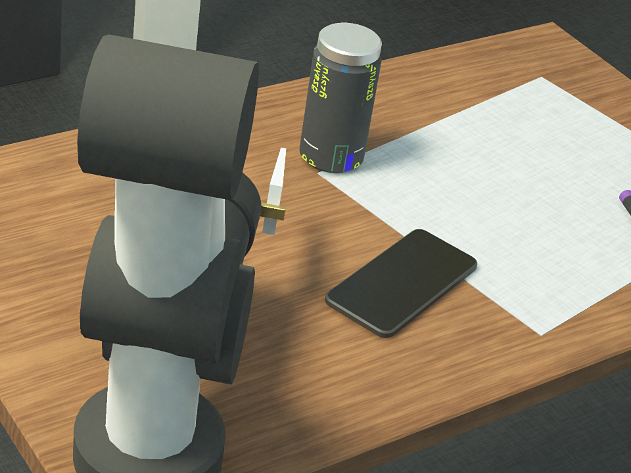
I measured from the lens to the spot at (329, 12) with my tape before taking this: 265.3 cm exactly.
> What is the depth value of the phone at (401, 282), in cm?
Depth: 107.6 cm.
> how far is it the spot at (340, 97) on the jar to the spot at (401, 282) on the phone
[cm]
16.2 cm
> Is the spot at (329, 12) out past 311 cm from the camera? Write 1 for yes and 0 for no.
0
